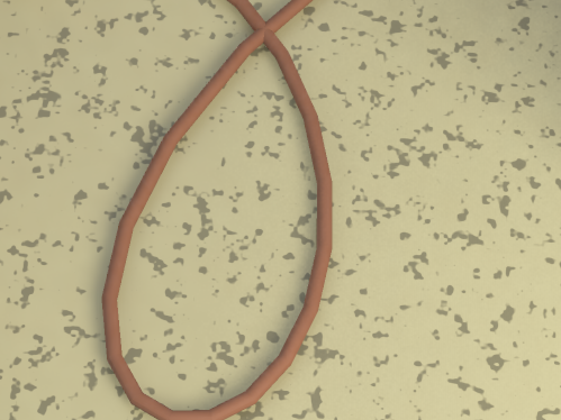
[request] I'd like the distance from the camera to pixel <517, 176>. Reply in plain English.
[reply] It's 75.8 cm away.
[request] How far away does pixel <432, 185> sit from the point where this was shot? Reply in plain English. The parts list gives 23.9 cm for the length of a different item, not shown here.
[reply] Close to 75.4 cm.
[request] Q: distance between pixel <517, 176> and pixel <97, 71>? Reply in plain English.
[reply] Close to 13.3 cm.
